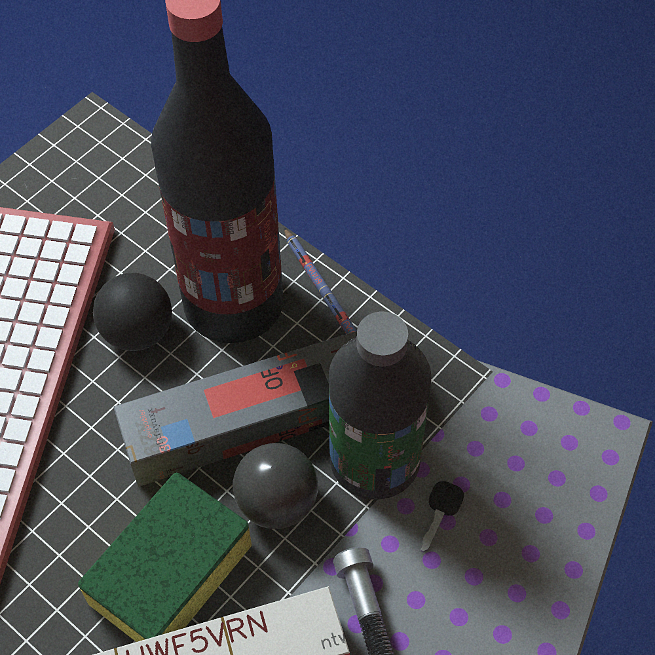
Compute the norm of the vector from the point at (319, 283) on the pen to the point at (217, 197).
18 cm
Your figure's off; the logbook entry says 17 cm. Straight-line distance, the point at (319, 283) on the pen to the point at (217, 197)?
17 cm
